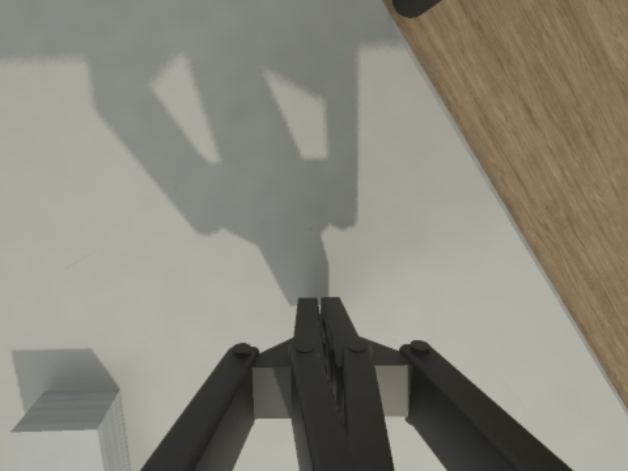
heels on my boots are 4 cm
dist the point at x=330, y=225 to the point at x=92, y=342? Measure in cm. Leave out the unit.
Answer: 9
